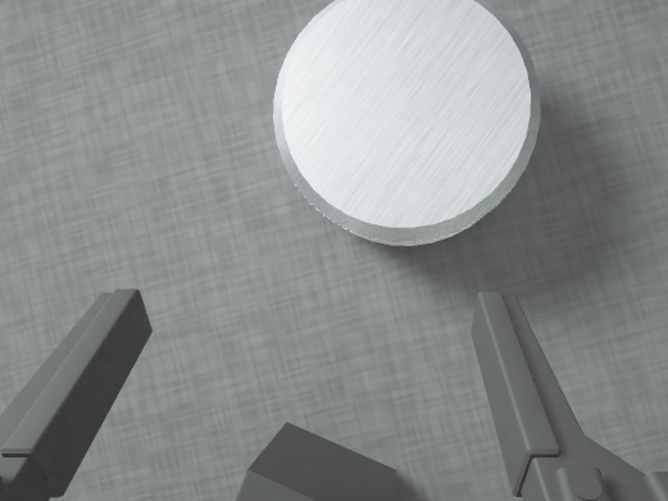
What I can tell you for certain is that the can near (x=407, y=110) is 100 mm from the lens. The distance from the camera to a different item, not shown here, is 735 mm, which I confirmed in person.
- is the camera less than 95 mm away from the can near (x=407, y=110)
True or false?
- False
